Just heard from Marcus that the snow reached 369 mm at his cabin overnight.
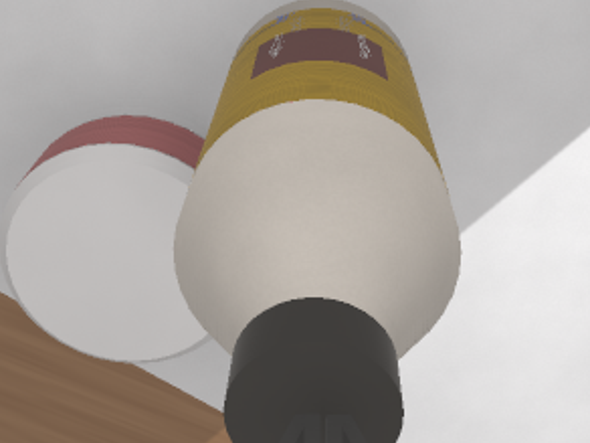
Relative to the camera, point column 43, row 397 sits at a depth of 360 mm.
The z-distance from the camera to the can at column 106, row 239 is 284 mm.
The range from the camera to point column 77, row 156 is 273 mm.
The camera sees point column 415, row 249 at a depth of 169 mm.
